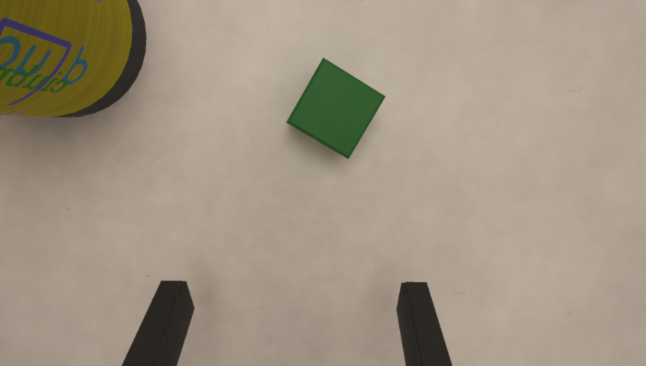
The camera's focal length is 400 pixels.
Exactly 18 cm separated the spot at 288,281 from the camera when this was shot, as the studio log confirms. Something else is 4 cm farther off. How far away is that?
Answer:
22 cm
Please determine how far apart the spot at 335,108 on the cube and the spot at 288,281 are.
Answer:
8.3 cm
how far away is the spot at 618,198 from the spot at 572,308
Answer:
5.7 cm
